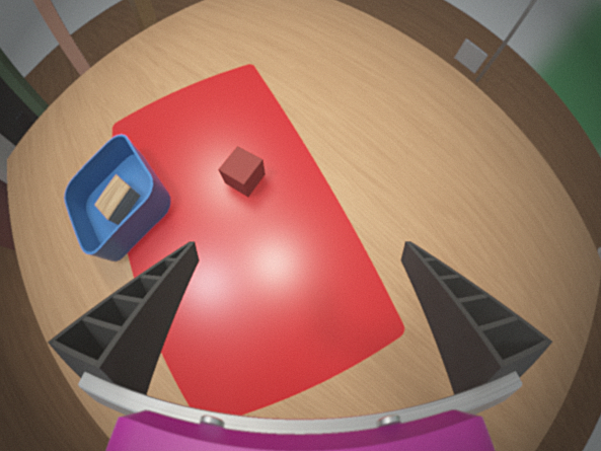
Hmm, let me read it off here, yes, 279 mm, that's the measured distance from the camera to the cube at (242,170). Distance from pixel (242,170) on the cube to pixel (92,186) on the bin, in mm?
267 mm

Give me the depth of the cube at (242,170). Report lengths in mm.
279 mm

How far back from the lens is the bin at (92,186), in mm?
291 mm

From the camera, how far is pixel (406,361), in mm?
264 mm

